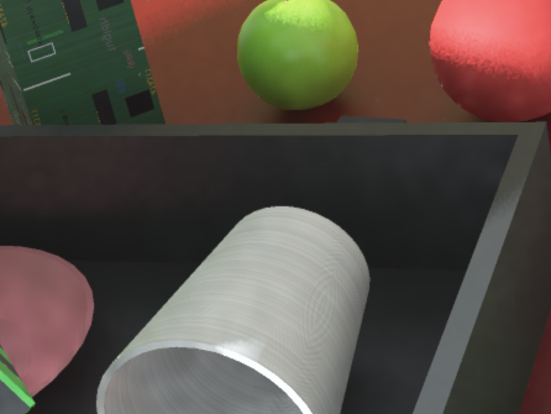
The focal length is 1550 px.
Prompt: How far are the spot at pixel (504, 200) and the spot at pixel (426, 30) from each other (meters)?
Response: approx. 0.324 metres

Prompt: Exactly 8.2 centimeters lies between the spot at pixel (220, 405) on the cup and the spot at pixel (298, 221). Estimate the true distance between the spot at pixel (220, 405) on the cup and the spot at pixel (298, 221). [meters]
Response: 0.082 metres

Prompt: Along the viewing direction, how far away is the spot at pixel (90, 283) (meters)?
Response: approx. 0.759 metres

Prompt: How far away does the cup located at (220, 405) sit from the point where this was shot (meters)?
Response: approx. 0.632 metres

